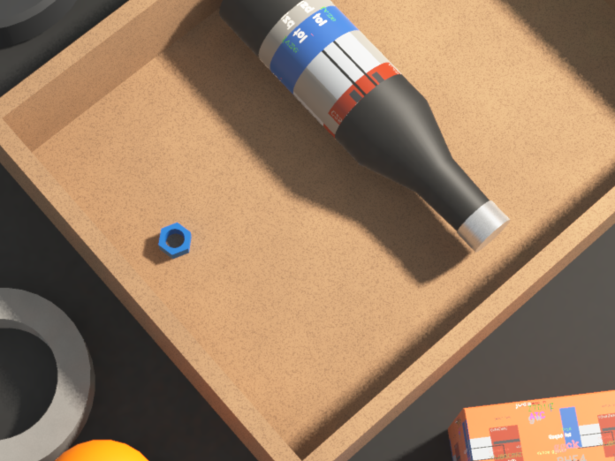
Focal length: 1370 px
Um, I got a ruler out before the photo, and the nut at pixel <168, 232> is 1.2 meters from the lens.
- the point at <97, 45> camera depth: 1.157 meters
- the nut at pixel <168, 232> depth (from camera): 1.2 meters
